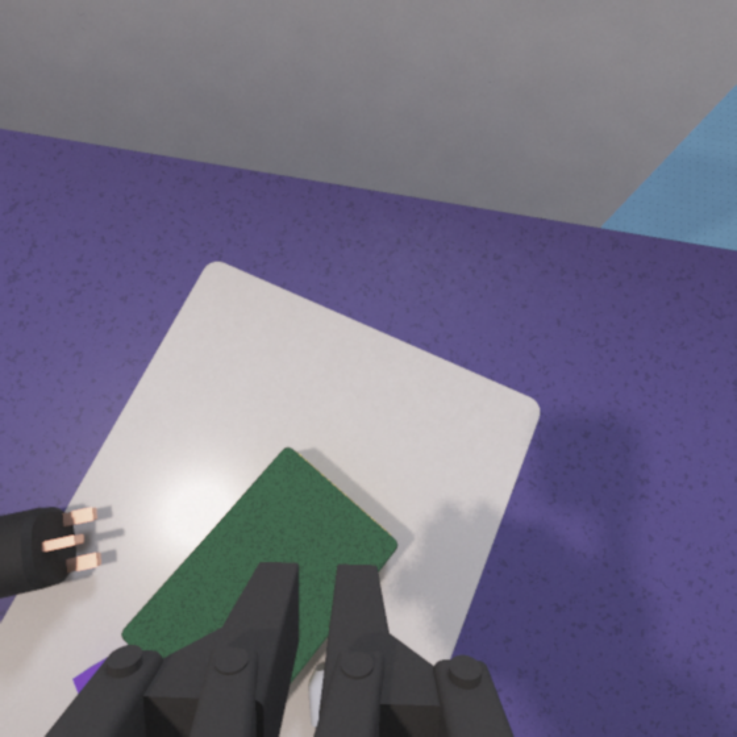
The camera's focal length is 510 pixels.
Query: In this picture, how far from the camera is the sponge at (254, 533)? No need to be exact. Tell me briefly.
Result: It's roughly 9 inches from the lens.
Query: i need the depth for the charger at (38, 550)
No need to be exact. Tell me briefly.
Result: 9 inches, roughly.
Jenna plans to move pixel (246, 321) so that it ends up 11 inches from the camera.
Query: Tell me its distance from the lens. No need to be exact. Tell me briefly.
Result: Close to 12 inches.
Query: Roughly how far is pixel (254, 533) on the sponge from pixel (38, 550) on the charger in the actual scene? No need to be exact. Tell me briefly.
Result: My estimate is 4 inches.
